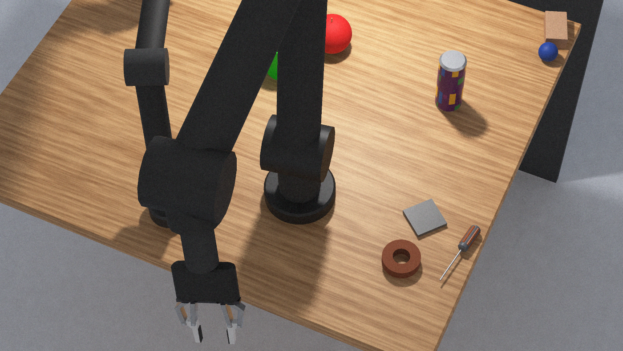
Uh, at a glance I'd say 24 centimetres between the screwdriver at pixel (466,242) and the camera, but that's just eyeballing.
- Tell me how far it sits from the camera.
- Maybe 229 centimetres.
